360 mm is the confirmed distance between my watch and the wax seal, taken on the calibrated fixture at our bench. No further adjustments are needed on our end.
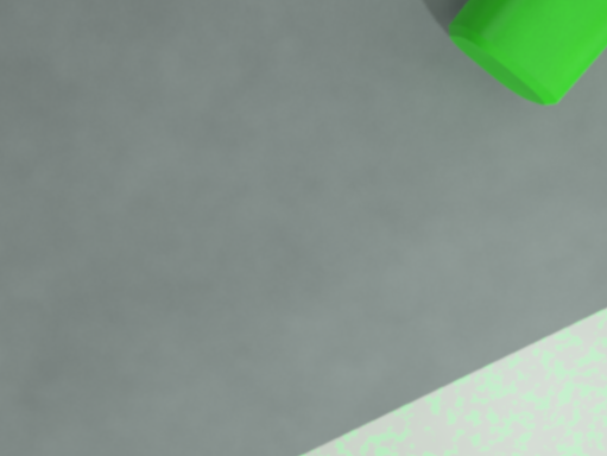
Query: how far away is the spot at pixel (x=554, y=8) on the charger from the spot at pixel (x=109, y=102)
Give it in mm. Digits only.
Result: 139
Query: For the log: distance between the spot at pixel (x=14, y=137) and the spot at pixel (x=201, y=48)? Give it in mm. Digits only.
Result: 71
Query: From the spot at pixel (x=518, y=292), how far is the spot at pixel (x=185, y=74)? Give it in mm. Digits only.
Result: 144
